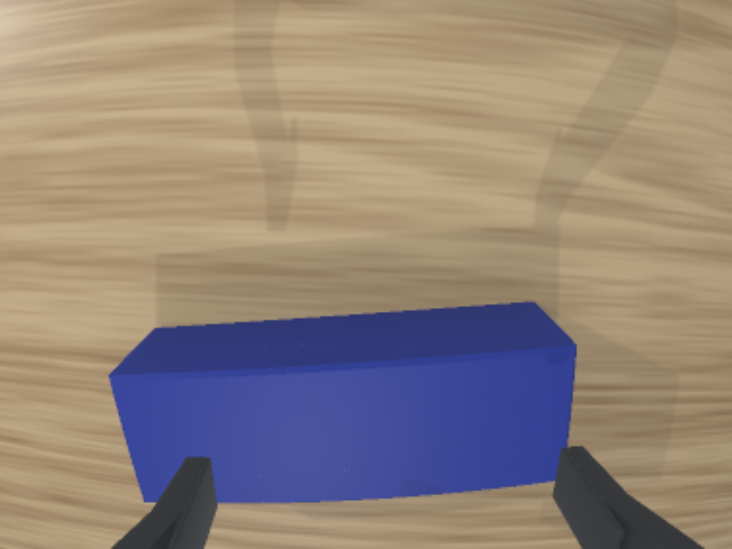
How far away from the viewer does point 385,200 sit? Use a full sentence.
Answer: Point 385,200 has a depth from the camera of 18.7 cm.
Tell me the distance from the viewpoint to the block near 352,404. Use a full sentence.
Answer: Seen from the camera, the block near 352,404 lies at a depth of 15.5 cm.
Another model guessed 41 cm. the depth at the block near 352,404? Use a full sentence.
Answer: The range from the camera to the block near 352,404 is 15.5 cm.
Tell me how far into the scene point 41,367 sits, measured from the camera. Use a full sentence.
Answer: Relative to the camera, point 41,367 sits at a depth of 20.1 cm.
